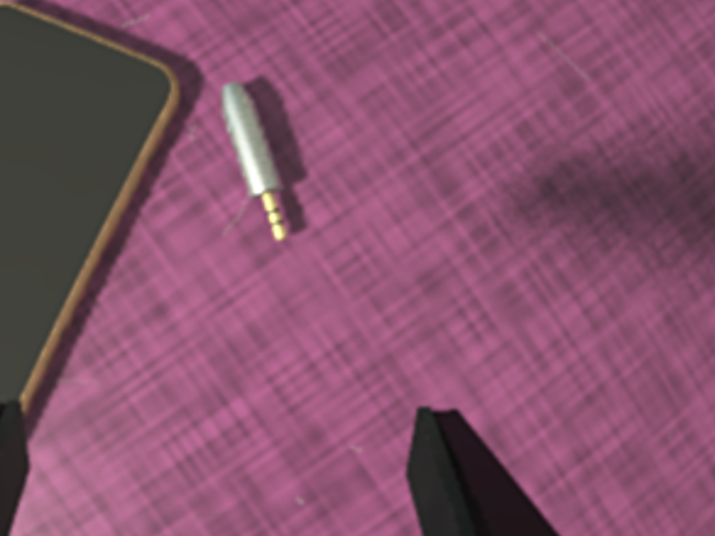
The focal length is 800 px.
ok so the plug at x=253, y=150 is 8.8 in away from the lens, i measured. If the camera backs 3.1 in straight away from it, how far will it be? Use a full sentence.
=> It works out to 11.9 in.
